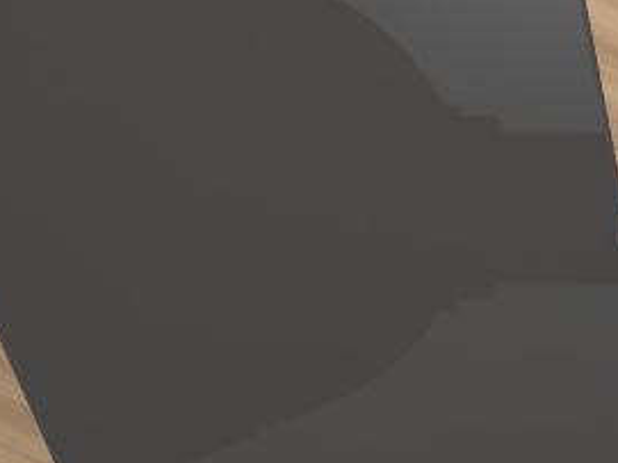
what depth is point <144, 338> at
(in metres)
0.166

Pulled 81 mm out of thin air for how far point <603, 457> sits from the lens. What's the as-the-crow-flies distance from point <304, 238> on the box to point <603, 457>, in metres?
0.054

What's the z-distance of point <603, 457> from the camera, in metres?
0.173

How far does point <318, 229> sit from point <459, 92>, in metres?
0.025

